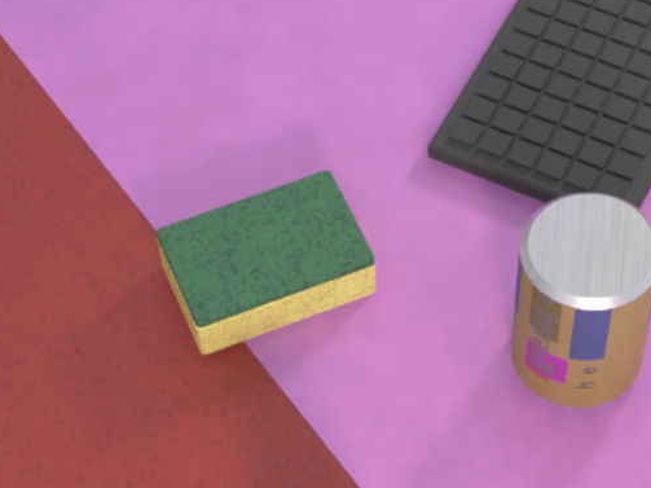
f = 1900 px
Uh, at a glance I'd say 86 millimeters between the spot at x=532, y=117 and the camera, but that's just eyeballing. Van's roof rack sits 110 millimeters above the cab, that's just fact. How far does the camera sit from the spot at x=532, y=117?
Close to 1156 millimeters.
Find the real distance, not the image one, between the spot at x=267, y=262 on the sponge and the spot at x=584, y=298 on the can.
That's roughly 199 millimeters.
